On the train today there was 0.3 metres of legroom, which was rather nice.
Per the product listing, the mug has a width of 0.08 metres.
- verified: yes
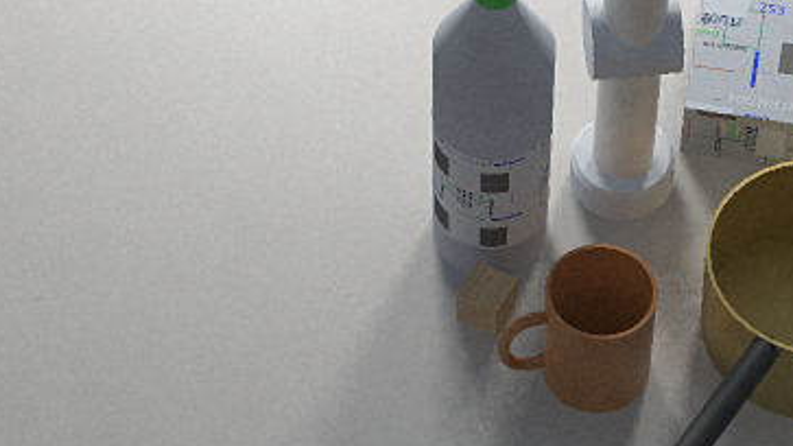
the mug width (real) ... 0.08 metres
